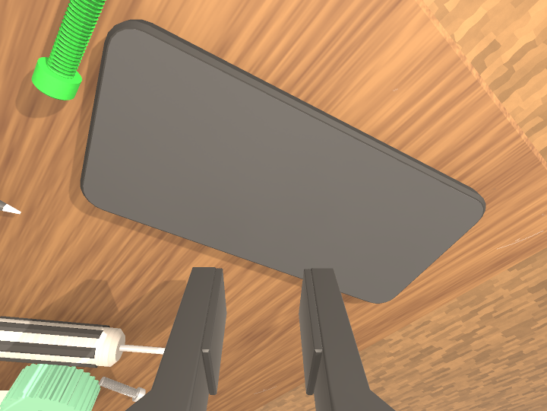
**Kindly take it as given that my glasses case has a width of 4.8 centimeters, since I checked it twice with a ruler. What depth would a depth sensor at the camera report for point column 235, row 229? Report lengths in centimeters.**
The distance from the camera to point column 235, row 229 is 13.9 centimeters.

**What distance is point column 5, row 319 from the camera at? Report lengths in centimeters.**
The distance from the camera to point column 5, row 319 is 18.2 centimeters.

